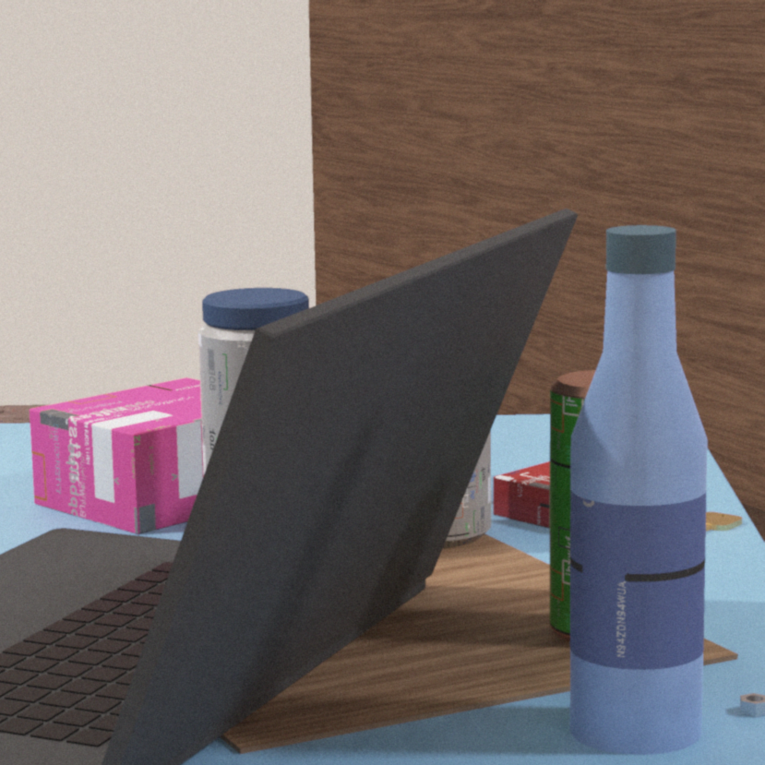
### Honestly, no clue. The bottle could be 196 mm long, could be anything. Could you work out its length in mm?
Roughly 235 mm

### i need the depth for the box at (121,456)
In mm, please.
Roughly 1379 mm

